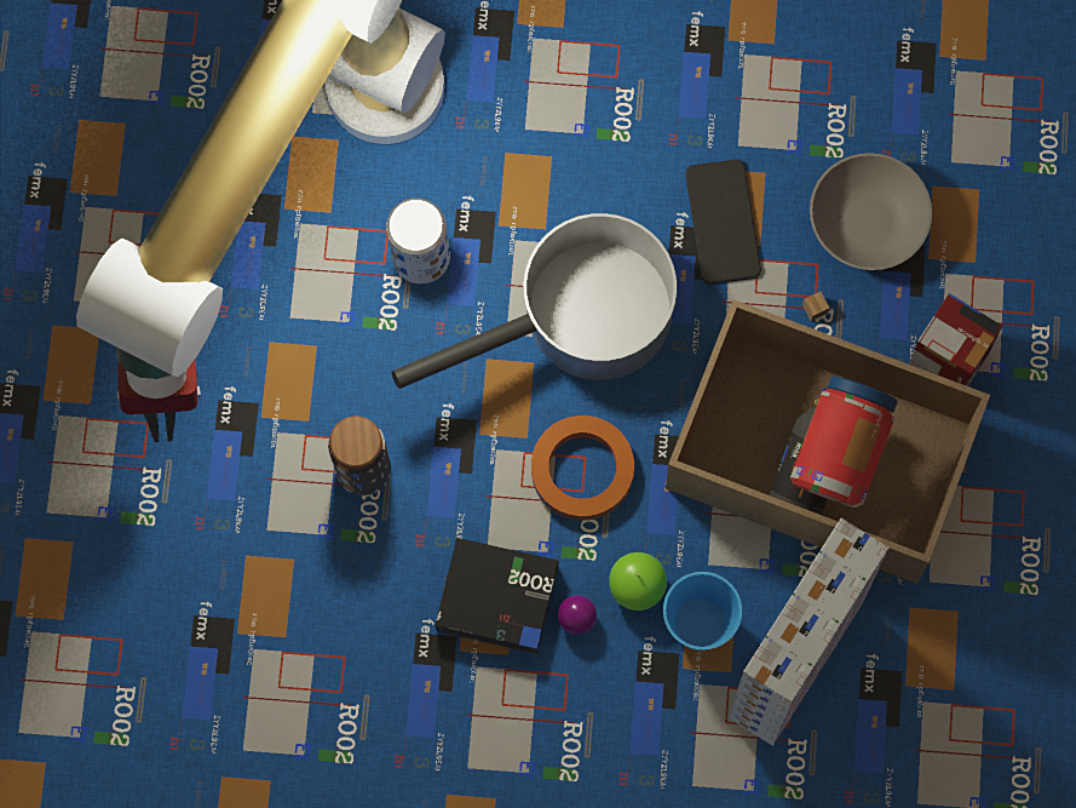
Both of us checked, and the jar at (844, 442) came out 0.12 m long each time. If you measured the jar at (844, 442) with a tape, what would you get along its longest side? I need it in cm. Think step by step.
Actual size ≈ 12.0 cm (your figure)
No estimate is needed, so the answer is 12.0 cm.
